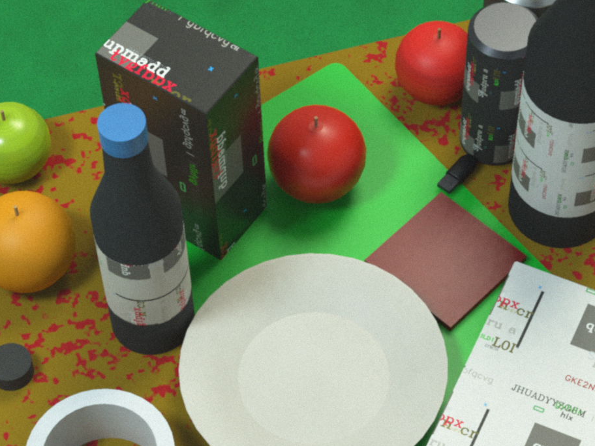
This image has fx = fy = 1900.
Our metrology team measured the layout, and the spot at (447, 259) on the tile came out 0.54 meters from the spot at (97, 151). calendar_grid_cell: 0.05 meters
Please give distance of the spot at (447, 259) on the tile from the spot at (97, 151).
0.54 meters
